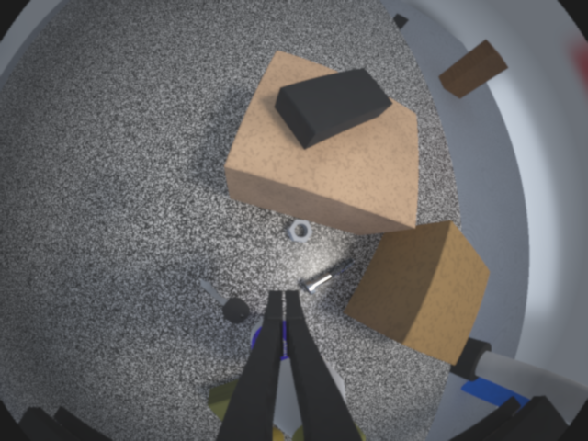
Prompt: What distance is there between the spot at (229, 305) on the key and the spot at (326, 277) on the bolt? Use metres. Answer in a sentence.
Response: That's roughly 0.093 meters.

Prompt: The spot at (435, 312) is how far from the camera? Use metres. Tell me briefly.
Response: Maybe 0.124 meters.

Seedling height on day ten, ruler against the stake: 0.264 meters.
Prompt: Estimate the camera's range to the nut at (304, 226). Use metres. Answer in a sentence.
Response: That's 0.198 meters.

